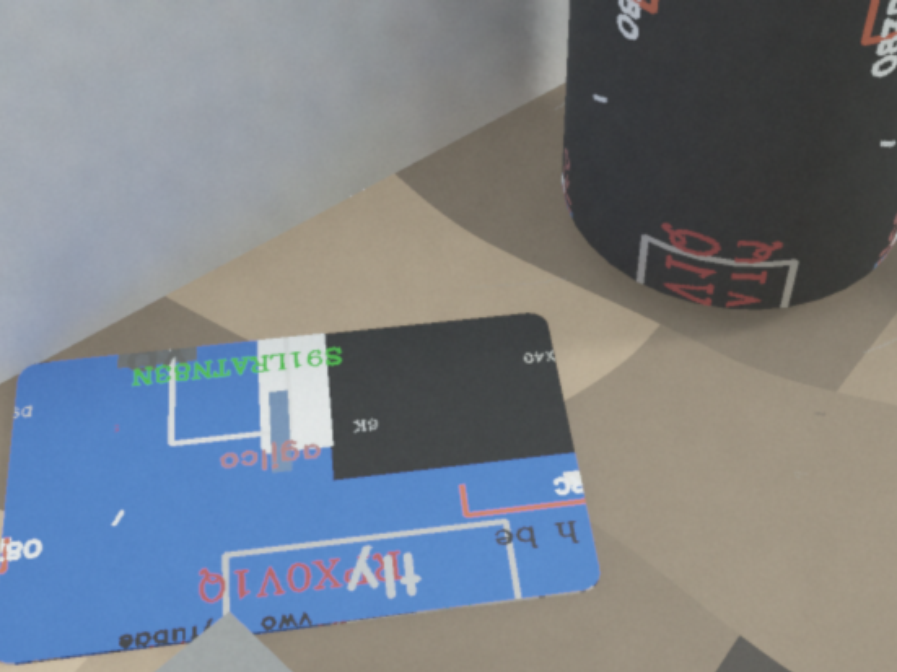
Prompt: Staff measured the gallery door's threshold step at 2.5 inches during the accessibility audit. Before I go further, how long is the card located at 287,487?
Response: Roughly 3 inches at its longest.

